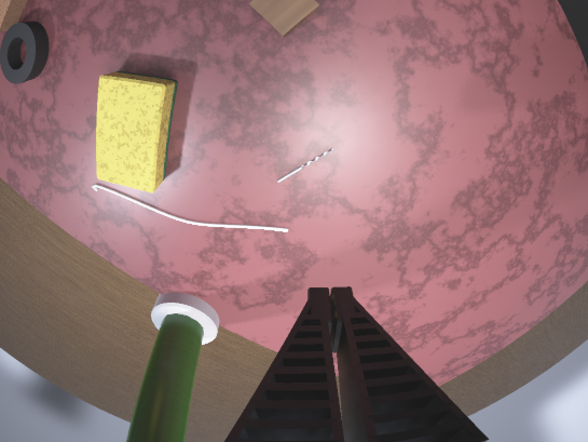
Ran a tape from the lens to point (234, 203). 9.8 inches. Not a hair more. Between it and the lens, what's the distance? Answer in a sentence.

It's 9.8 inches, as stated.

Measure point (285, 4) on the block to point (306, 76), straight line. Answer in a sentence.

I get 2.3 inches.

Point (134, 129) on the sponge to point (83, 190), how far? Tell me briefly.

Straight line: 4.5 inches.

